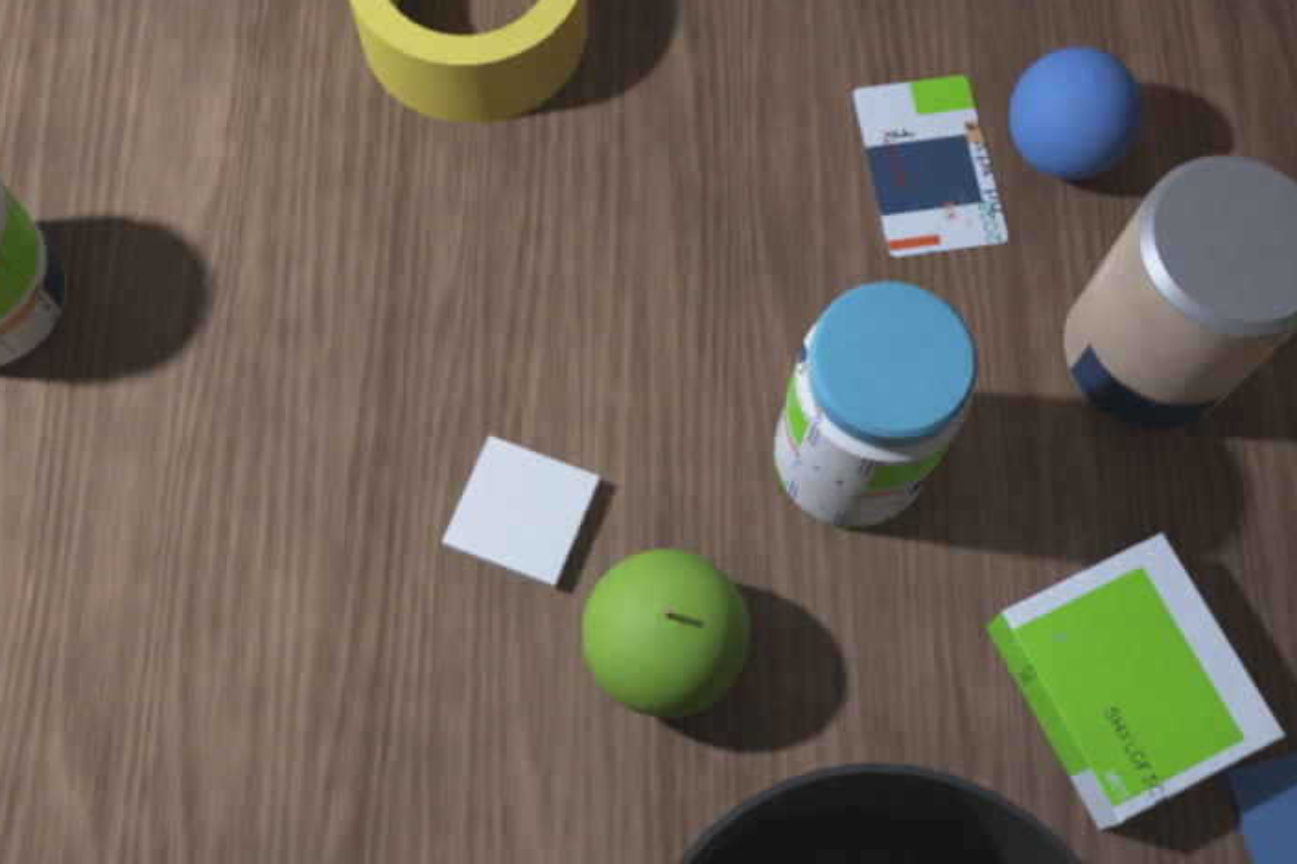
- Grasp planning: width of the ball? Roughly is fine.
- Approx. 5cm
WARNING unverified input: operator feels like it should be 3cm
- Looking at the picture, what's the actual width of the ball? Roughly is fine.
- Approx. 5cm
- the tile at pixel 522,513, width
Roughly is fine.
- Approx. 5cm
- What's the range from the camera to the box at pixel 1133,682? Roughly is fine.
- Approx. 59cm
